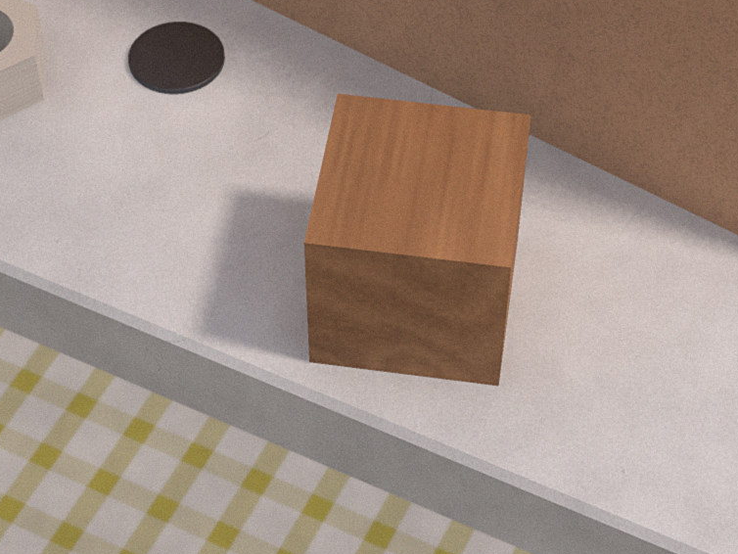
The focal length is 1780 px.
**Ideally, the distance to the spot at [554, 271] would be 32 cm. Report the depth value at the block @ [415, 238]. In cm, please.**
39

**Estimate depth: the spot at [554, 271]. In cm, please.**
44

